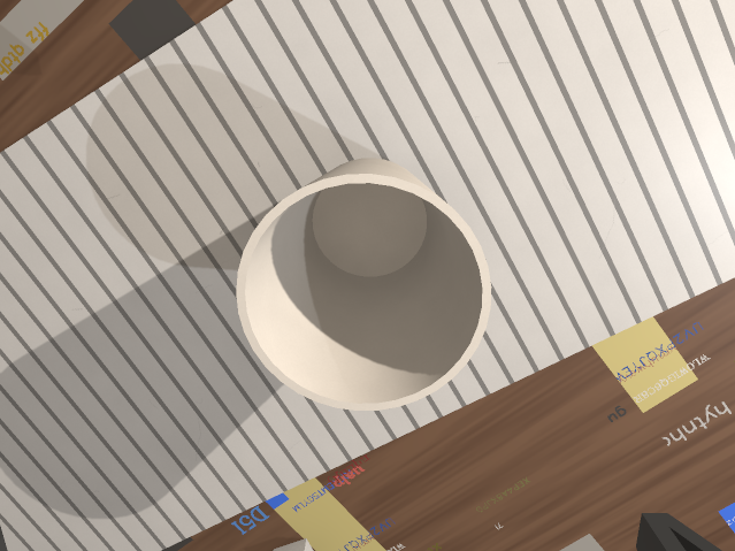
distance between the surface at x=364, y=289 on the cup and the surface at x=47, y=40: 17.9 cm
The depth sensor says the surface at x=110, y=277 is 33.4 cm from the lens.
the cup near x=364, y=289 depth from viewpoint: 31.5 cm
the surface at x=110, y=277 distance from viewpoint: 33.4 cm
